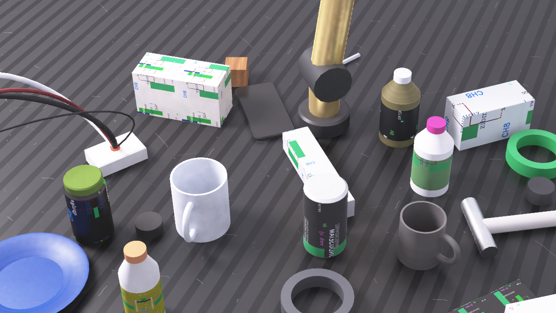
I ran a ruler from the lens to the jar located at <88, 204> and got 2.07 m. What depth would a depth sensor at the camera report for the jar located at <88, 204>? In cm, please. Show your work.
Depth = 207.0 cm (from the question)
There's nothing to calculate: the depth is 207.0 cm.
